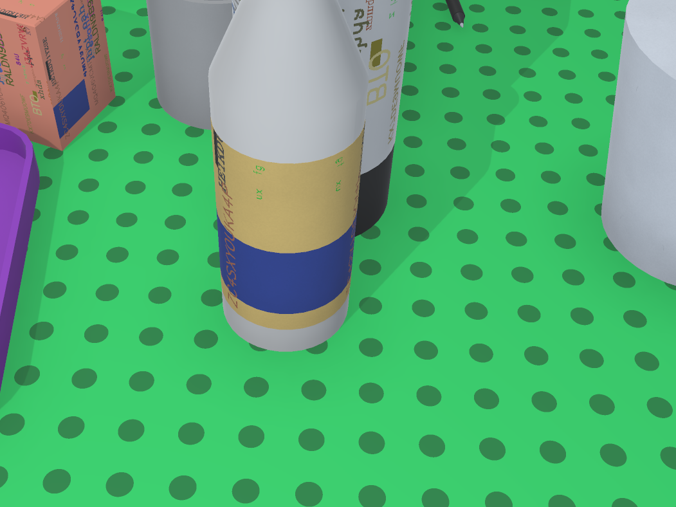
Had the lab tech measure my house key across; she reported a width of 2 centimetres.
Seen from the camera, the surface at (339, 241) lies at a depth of 35 centimetres.
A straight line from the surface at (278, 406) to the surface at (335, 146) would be 12 centimetres long.
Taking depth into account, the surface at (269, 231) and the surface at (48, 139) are 19 centimetres apart.
